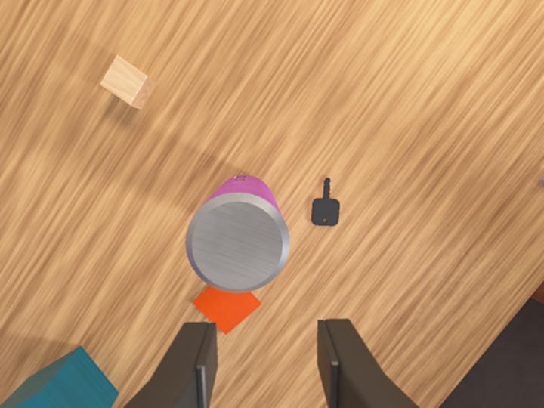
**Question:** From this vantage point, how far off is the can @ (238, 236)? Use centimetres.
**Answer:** 15.8 cm

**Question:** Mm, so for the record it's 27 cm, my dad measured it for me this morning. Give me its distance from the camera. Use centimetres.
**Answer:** 27 cm

